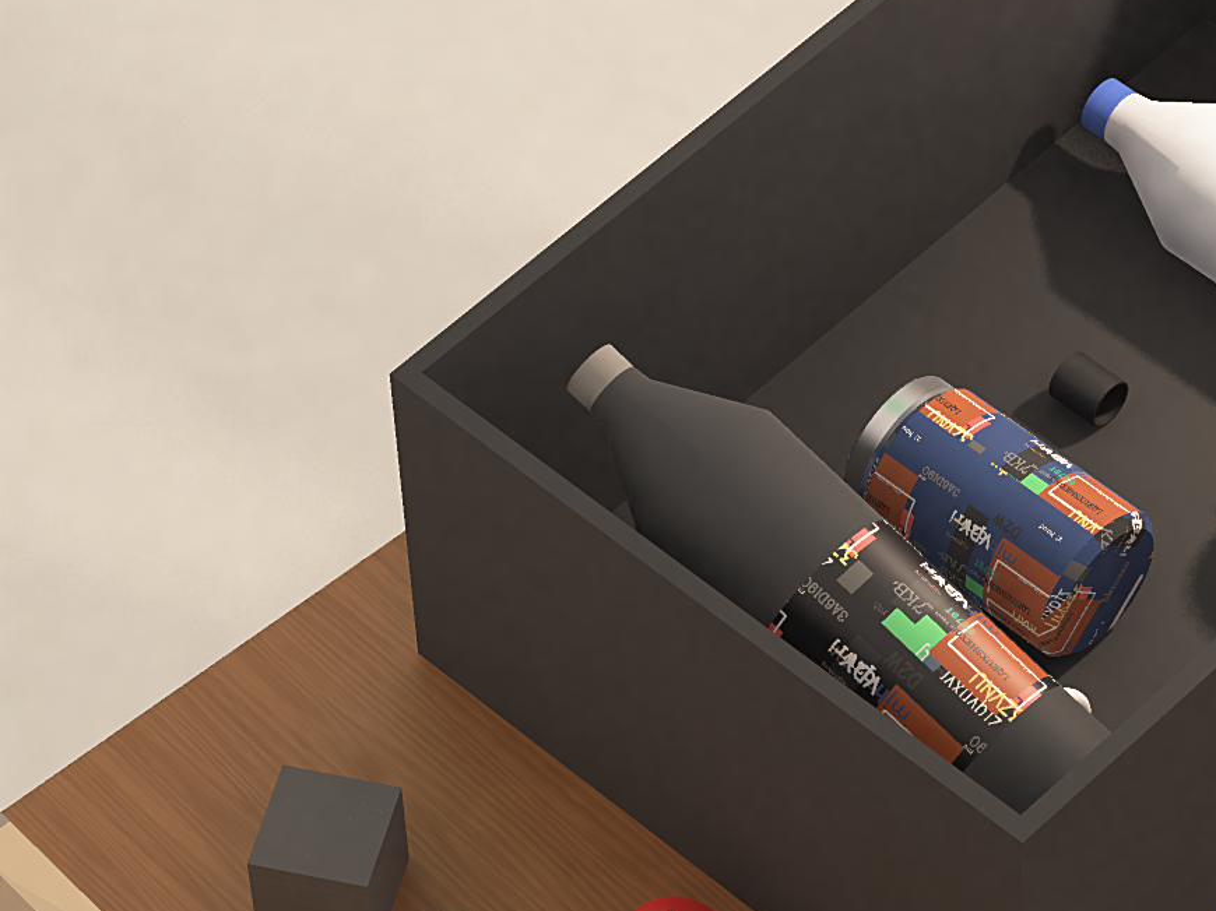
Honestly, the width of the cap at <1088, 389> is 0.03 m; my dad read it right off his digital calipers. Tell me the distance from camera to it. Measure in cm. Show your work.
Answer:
Actual span = 3.0 cm (from the question)
Opposite edges: (1072, 411), (1104, 366)
Apparent span = sqrt((1104 - 1072)^2 + (411 - 366)^2) = 55 px
Focal length: about 6200 px
Depth = focal length * actual span / apparent span = 6200 * 3.0 / 55 = 338.2 cm
